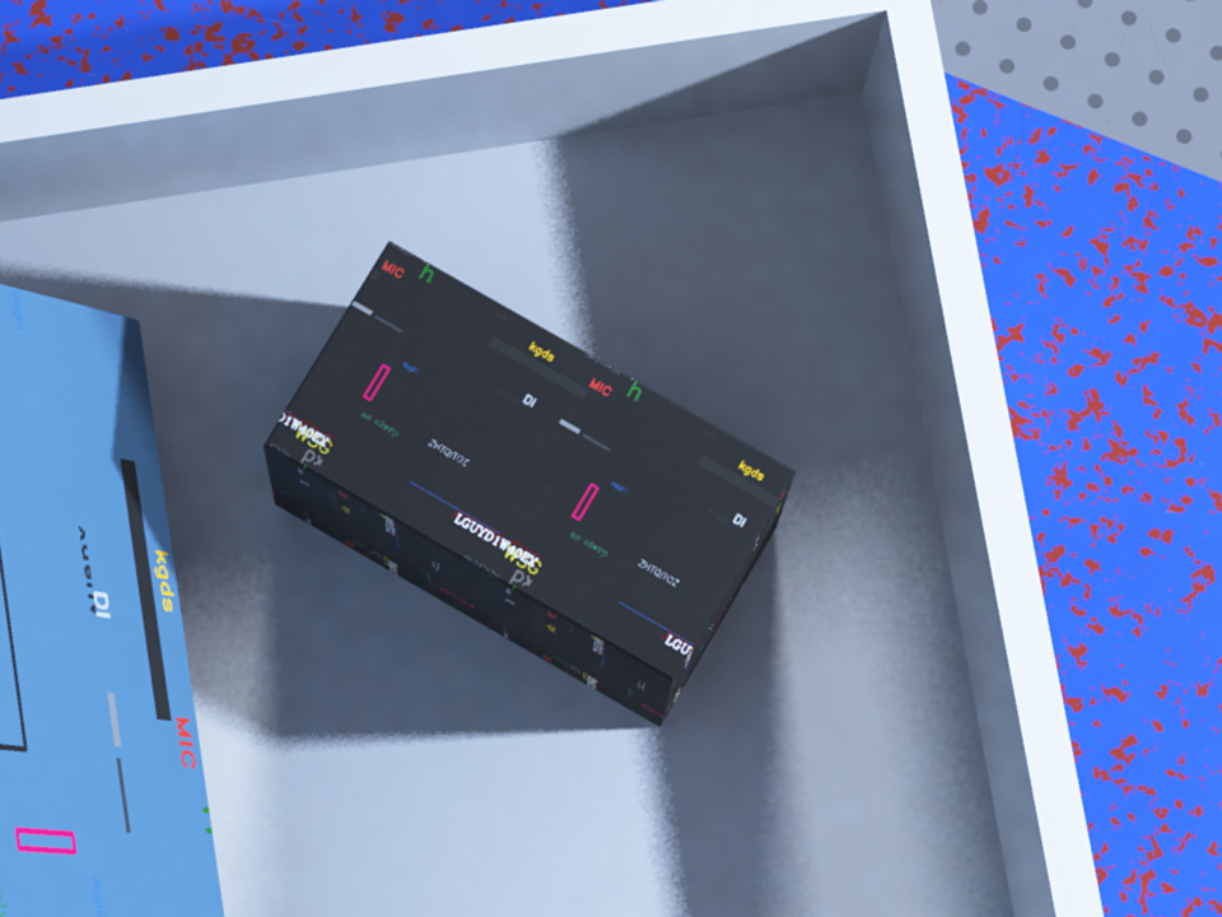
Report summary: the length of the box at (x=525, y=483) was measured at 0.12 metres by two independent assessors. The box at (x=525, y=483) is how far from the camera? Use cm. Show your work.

Actual span = 12.0 cm (as stated)
Endpoints: (315, 360), (733, 602)
Span in the image = √((733 - 315)² + (602 - 360)²) = 483 px
Focal length ≈ 4270 px
Distance = focal length × actual span / span in the image = 4270 × 12.0 / 483 = 106.1 cm
